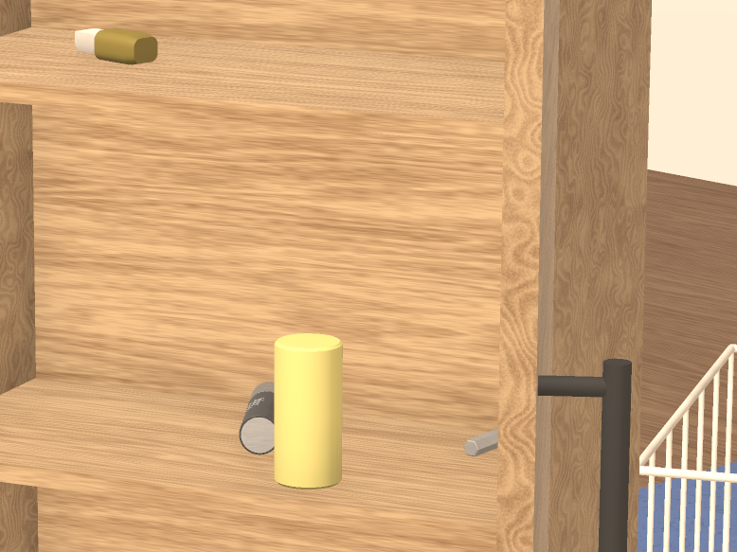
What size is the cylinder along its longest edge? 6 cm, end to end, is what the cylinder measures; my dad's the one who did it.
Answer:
6 cm
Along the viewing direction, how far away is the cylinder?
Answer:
141 cm
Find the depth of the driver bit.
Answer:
147 cm
